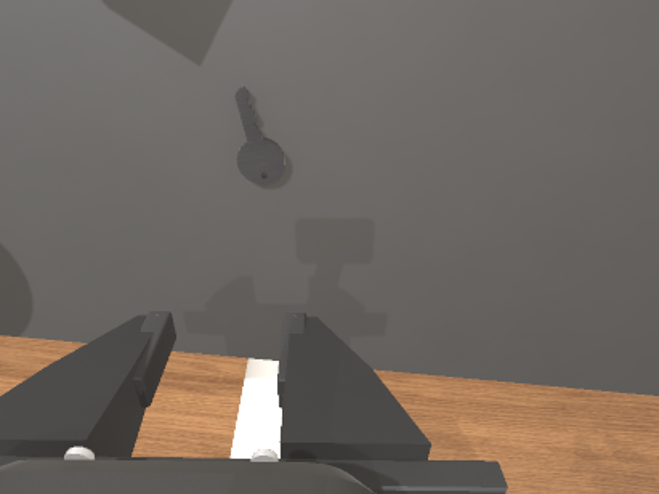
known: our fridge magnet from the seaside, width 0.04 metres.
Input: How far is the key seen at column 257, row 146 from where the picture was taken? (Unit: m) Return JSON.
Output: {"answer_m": 0.22}
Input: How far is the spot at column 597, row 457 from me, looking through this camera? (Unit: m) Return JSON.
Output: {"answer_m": 1.63}
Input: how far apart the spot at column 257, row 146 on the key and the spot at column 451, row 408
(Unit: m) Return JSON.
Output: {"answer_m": 1.43}
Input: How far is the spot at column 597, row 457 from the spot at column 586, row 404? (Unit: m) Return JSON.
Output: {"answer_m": 0.33}
